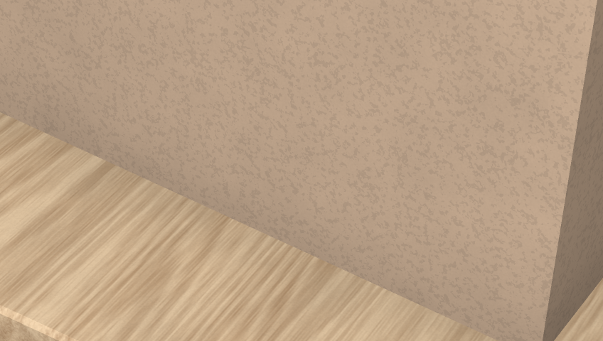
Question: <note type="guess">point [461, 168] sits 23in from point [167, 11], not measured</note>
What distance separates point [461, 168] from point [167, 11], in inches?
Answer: 4.8in

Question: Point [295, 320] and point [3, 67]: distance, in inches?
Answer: 6.6in

